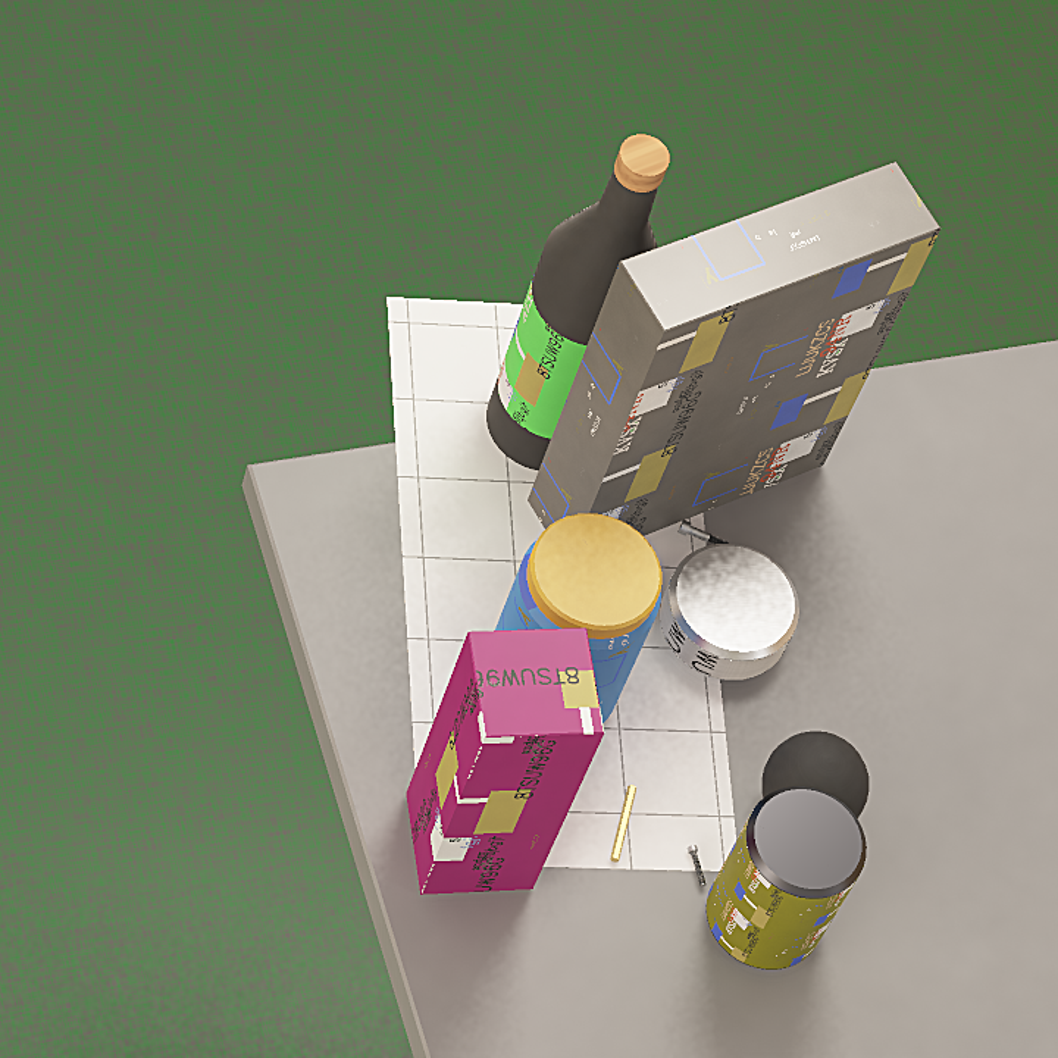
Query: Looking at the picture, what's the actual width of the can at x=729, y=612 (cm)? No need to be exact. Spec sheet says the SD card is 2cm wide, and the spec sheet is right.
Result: 8cm
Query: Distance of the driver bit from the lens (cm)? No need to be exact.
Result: 257cm
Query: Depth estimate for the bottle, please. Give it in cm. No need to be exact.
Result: 254cm
